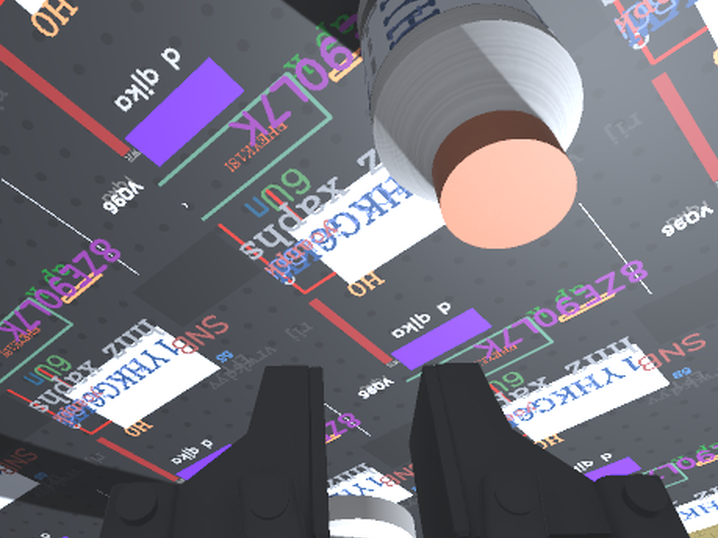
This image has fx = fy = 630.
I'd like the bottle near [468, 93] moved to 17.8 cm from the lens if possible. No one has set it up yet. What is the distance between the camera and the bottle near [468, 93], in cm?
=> 14.8 cm
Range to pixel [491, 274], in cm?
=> 31.7 cm
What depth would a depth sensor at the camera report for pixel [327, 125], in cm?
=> 25.7 cm
